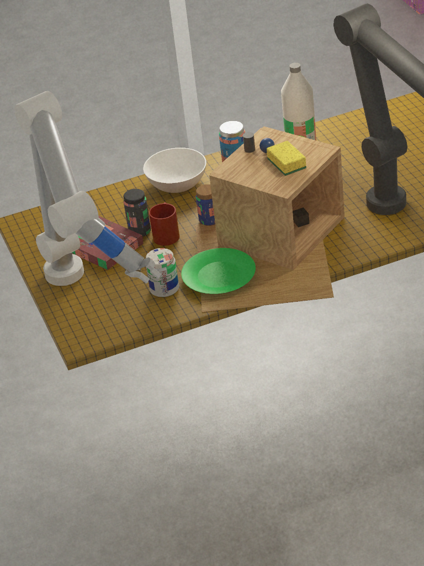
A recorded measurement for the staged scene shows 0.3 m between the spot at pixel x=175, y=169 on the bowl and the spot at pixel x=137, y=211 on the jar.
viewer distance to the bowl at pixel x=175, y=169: 3.9 m
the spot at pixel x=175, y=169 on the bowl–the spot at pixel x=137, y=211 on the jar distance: 0.3 m
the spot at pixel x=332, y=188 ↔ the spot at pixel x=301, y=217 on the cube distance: 0.1 m
